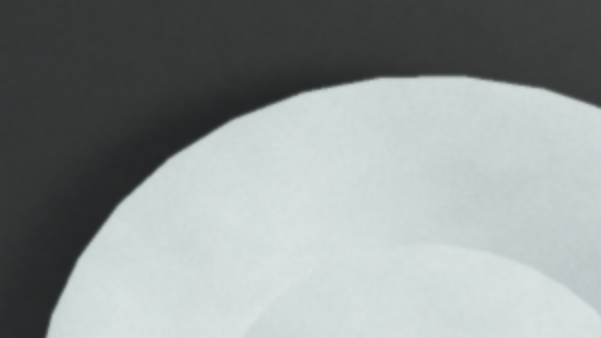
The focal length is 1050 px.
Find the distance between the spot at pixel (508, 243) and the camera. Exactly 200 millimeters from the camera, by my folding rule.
200 millimeters.
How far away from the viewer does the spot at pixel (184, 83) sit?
Approx. 207 millimeters.
